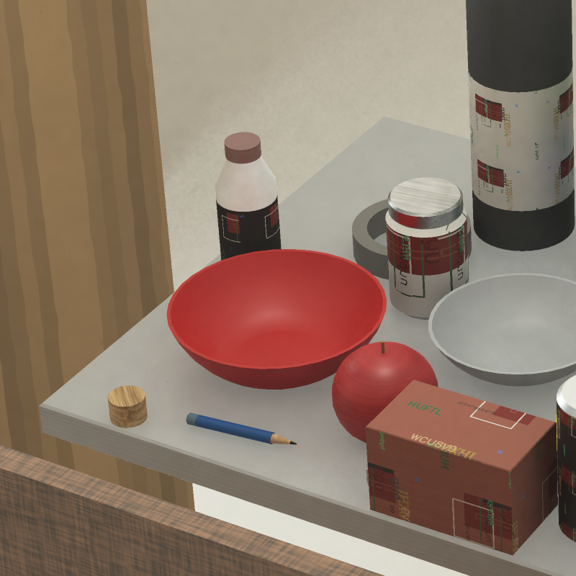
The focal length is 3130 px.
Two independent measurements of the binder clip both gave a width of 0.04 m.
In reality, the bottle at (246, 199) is 0.05 m wide.
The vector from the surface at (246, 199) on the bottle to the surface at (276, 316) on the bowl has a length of 0.1 m.
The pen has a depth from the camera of 2.45 m.
